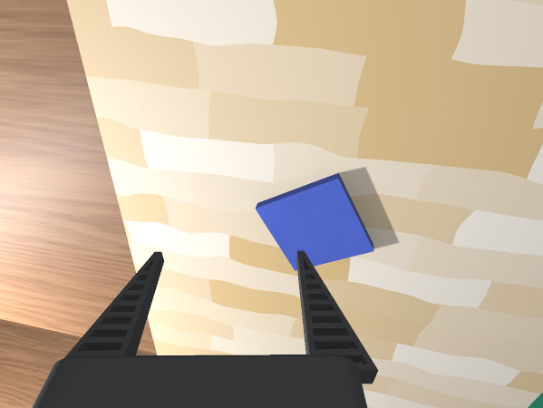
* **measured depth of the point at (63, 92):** 19.9 centimetres
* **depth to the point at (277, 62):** 16.3 centimetres
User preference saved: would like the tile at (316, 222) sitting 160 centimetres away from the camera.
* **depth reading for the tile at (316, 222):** 20.3 centimetres
